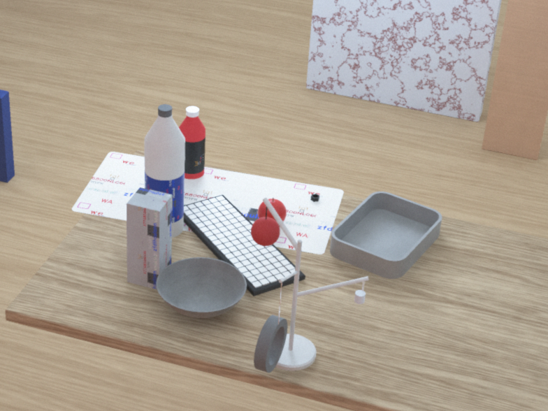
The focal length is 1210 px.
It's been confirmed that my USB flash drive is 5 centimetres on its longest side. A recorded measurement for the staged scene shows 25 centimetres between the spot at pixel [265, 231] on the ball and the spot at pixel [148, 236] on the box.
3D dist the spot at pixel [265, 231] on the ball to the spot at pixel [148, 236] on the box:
25 centimetres
